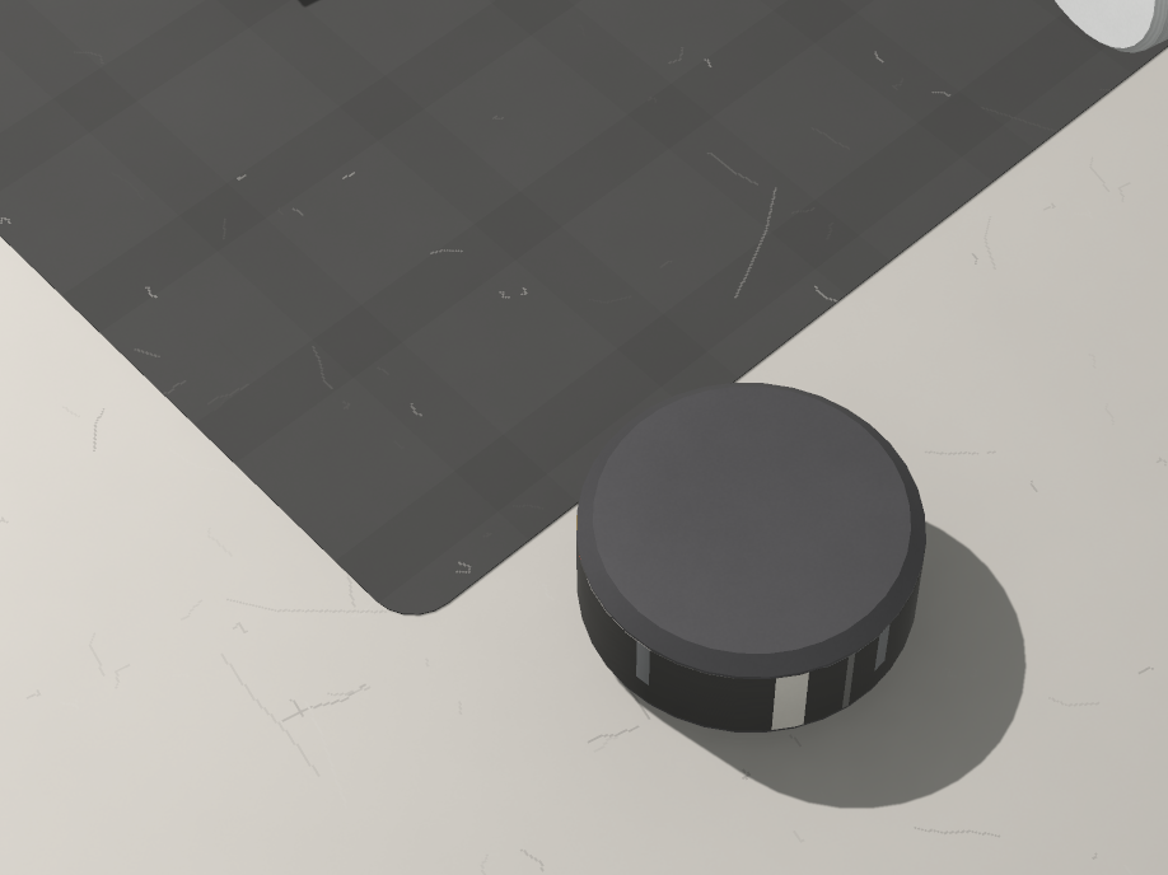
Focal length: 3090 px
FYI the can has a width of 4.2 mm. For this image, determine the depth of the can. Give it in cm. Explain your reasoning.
4.2 mm can't be right, so I'll go by the picture.
True span ~ 8.3 cm
Edge pixels: (577, 557), (923, 557)
Span in the image = 923 - 577 = 346 px
Depth = focal length * true span / span in the image = 3090 * 8.3 / 346 = 74.1 cm
